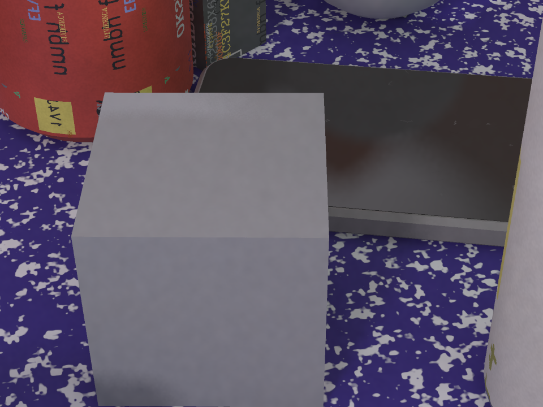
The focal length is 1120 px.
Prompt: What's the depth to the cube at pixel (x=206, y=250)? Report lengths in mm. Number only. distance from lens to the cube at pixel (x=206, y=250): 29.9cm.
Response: 299

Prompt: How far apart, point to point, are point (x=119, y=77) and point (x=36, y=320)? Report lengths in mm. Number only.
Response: 102

